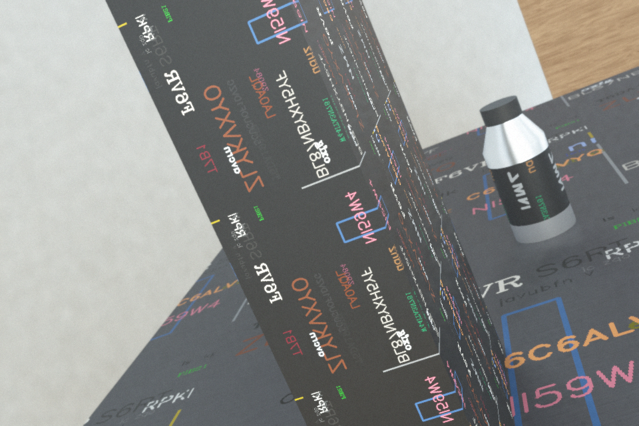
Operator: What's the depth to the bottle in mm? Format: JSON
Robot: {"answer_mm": 630}
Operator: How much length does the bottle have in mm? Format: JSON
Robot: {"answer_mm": 113}
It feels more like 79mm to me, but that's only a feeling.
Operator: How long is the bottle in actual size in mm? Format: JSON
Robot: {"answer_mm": 113}
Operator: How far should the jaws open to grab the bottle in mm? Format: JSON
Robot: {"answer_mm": 48}
